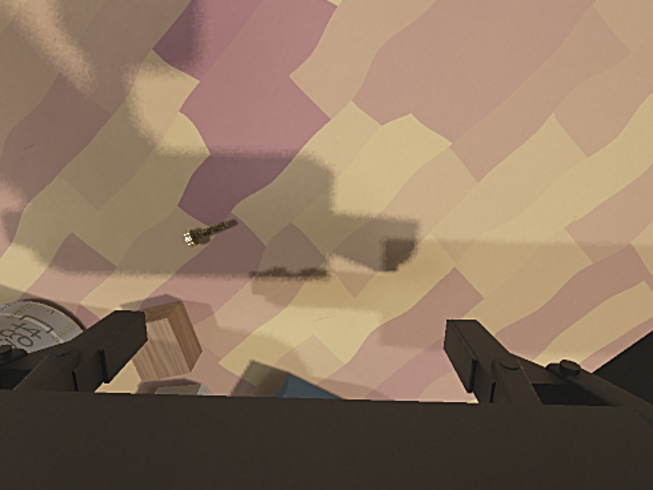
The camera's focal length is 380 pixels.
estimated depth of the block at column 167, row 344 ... 0.162 meters
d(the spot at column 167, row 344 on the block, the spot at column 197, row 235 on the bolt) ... 0.049 meters
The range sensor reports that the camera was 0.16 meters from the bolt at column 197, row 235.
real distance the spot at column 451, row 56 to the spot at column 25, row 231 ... 0.19 meters
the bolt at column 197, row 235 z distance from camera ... 0.16 meters
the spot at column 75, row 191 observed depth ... 0.159 meters
